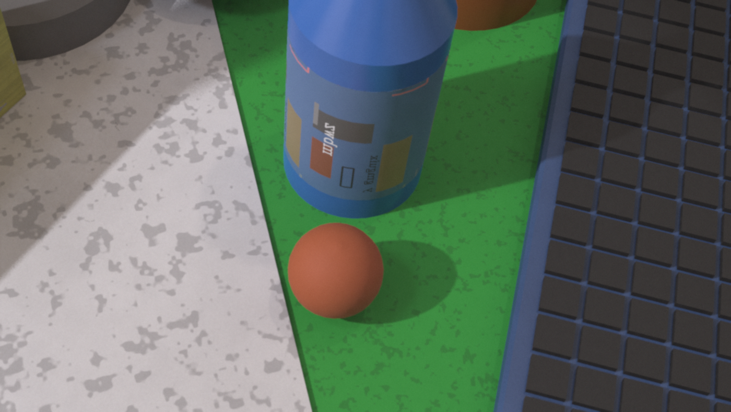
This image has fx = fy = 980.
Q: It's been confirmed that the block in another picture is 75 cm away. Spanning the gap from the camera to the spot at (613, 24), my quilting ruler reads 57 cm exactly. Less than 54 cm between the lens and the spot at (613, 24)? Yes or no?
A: no
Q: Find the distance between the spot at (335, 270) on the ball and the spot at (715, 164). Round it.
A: 22 cm
